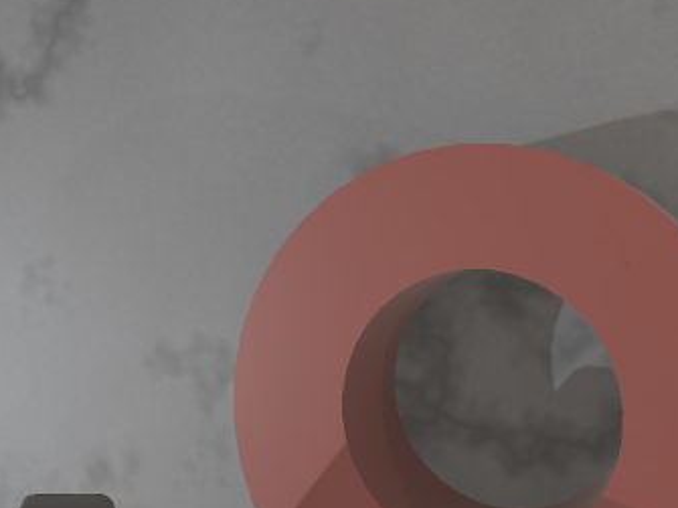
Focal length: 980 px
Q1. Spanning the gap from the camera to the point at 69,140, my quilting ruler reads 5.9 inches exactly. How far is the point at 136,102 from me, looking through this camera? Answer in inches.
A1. 5.7 inches

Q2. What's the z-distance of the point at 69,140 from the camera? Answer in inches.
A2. 5.9 inches

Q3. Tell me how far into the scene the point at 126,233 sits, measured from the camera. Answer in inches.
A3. 5.8 inches

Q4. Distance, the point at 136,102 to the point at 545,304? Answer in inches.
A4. 2.6 inches

